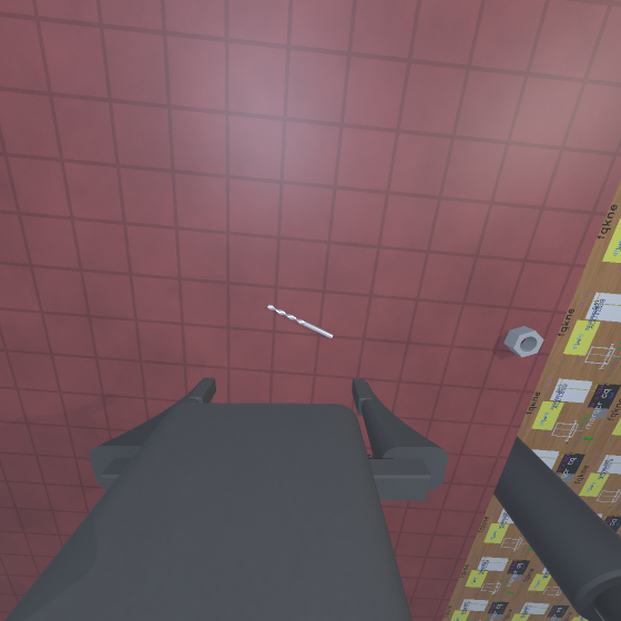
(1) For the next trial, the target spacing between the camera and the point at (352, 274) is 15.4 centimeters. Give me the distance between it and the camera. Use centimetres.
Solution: 18.3
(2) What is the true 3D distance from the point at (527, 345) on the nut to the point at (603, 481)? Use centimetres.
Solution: 157.2
